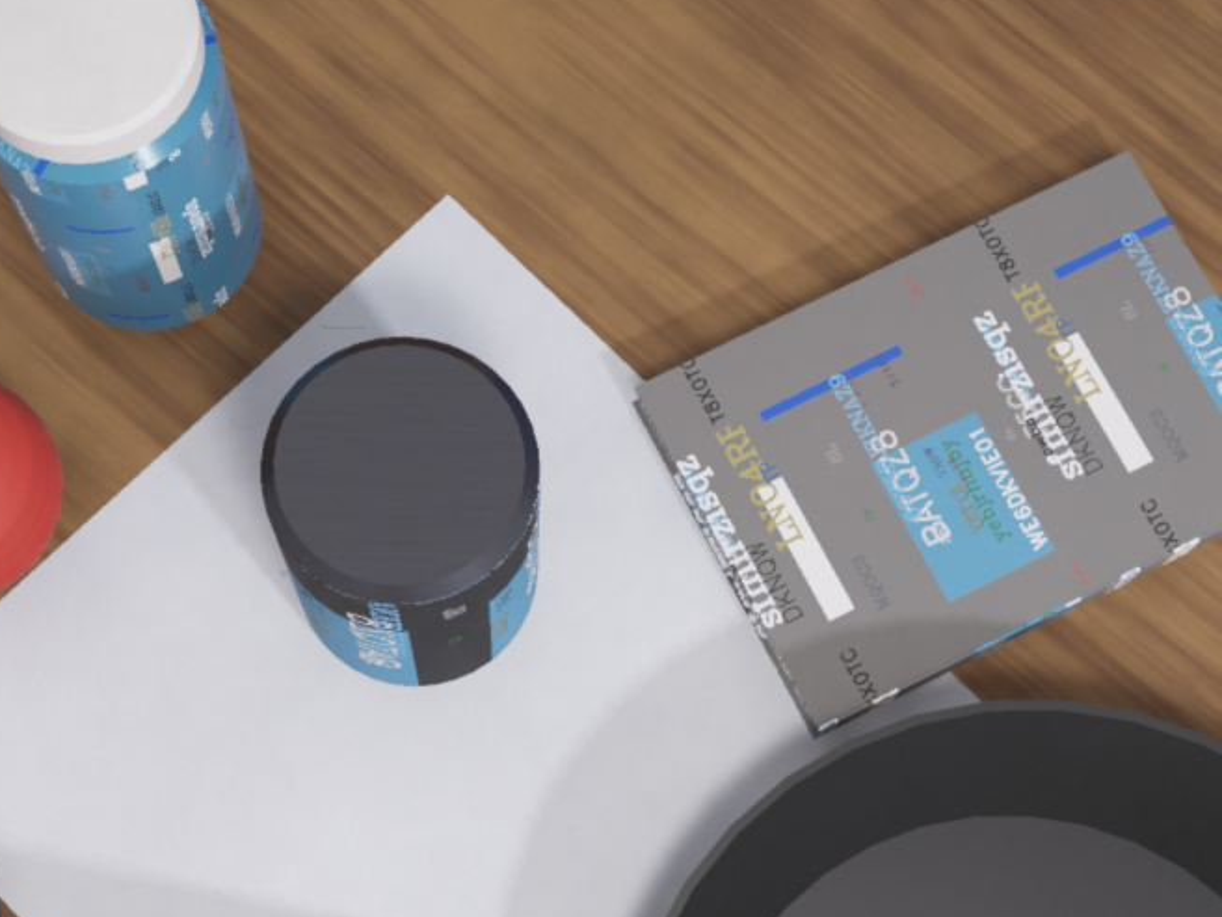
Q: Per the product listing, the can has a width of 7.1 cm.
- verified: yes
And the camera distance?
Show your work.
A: Real size ≈ 7.1 cm, as given
Edge pixels: (266, 511), (538, 511)
Apparent size = 538 - 266 = 272 px
Focal length ≈ 2300 px
Depth = focal length × real size / apparent size = 2300 × 7.1 / 272 = 60.0 cm
